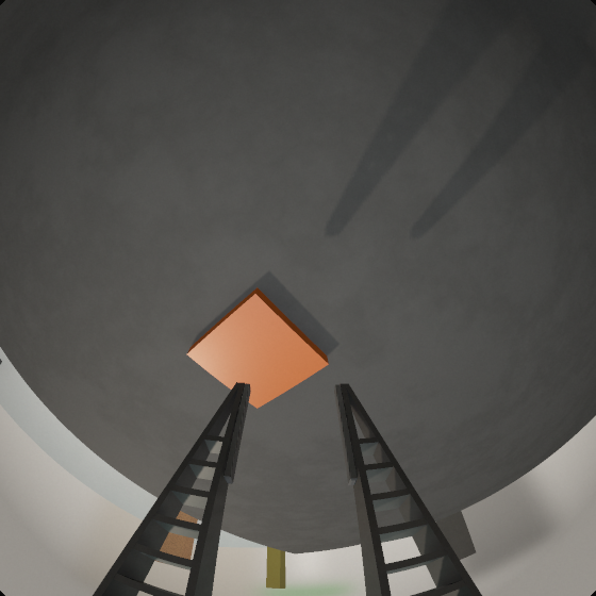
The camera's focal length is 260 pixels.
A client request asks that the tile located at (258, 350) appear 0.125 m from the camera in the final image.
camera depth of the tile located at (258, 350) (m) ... 0.129
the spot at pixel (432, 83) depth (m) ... 0.08
